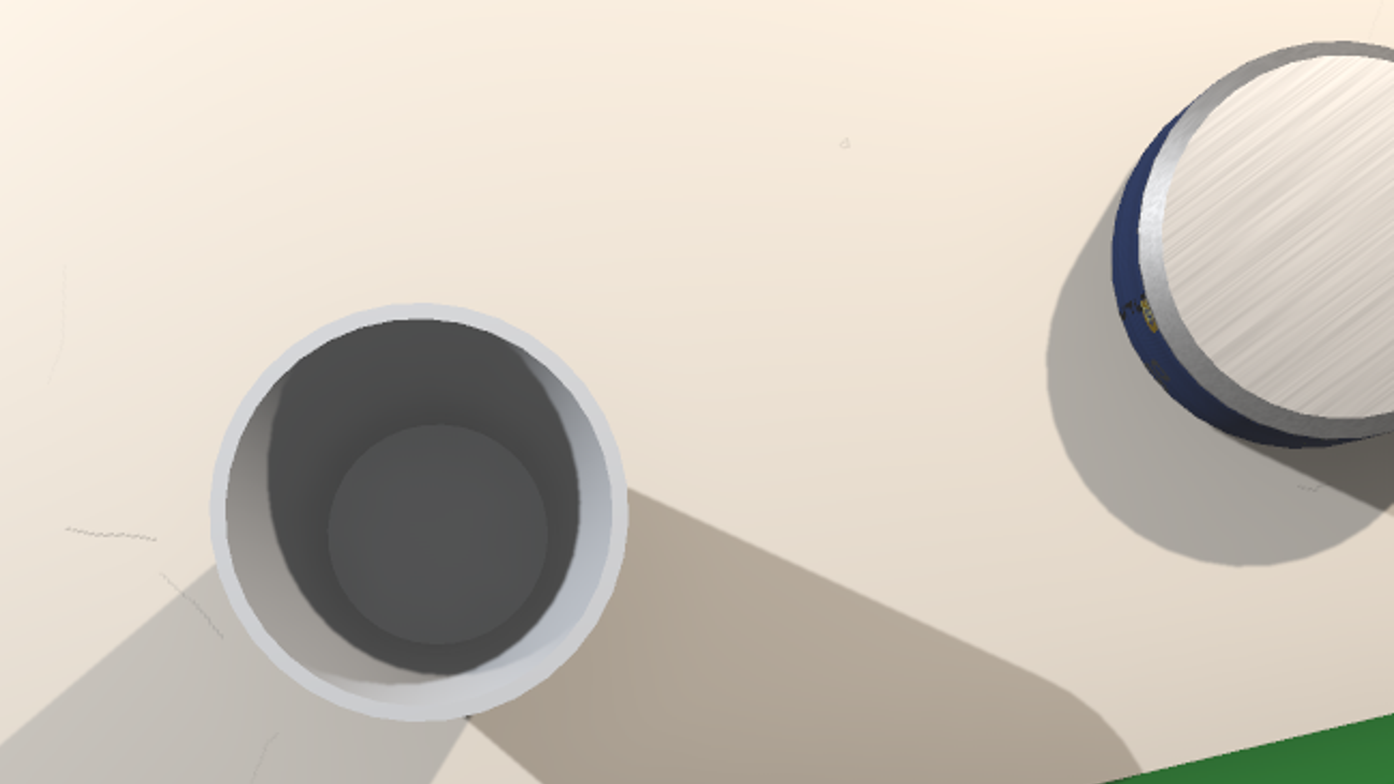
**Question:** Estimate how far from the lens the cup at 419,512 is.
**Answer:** 584 mm

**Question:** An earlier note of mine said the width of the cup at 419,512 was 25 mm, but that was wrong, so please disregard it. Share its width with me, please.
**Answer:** 78 mm

